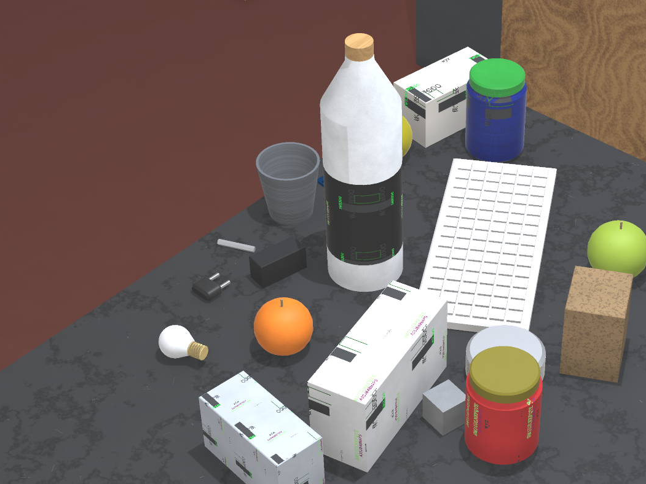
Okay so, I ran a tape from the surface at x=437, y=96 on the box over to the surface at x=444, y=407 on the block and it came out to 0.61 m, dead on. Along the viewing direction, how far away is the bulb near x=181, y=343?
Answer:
The camera sees the bulb near x=181, y=343 at a depth of 2.02 m.
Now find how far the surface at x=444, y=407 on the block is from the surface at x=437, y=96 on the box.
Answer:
Measured in 3D, the distance from the surface at x=437, y=96 on the box to the surface at x=444, y=407 on the block is 0.61 m.
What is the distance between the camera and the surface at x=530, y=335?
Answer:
The camera is separated from the surface at x=530, y=335 by 2 m.
